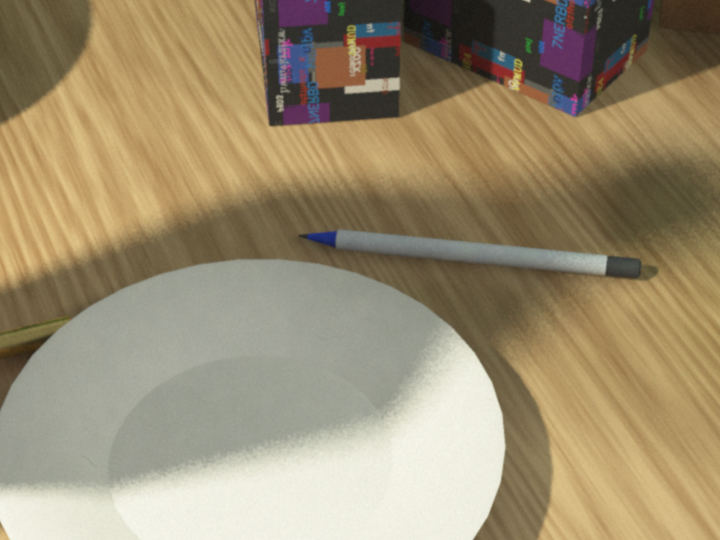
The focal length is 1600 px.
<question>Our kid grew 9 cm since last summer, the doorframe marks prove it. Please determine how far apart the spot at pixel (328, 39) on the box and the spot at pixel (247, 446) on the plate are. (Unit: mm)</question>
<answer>Around 196 mm</answer>
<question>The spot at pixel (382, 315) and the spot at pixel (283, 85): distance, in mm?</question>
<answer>Around 139 mm</answer>
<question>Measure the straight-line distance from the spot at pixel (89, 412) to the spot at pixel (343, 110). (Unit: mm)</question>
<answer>Around 199 mm</answer>
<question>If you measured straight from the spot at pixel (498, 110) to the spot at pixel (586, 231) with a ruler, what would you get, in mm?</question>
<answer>Around 86 mm</answer>
